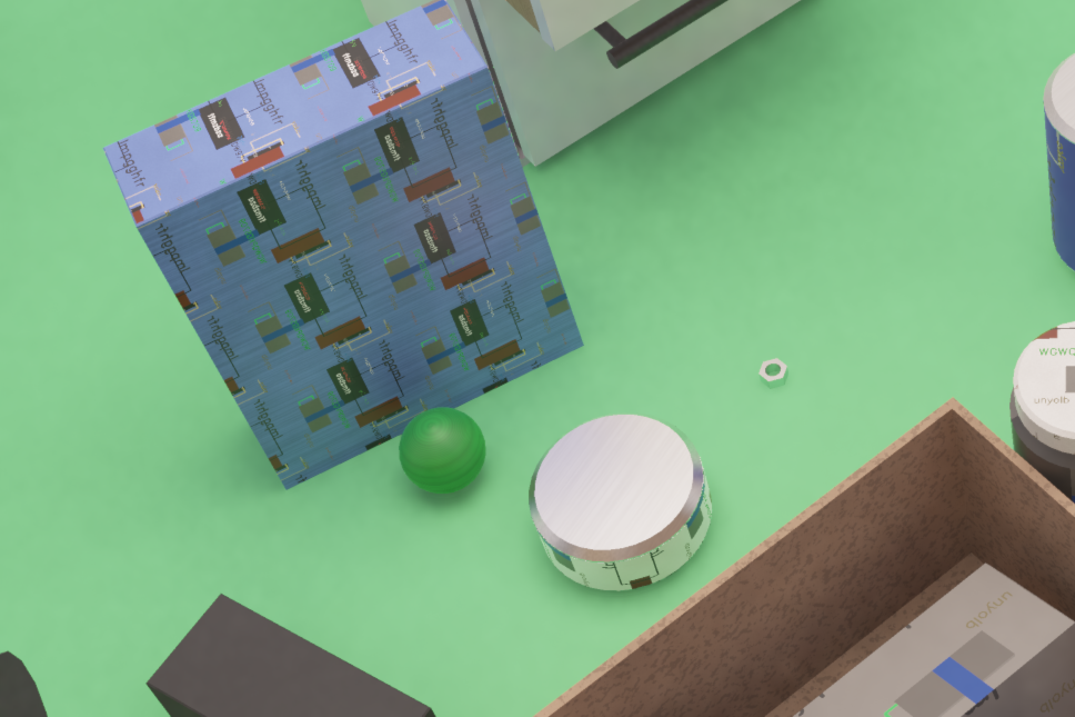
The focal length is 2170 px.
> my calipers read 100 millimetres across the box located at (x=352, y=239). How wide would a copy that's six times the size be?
600 millimetres
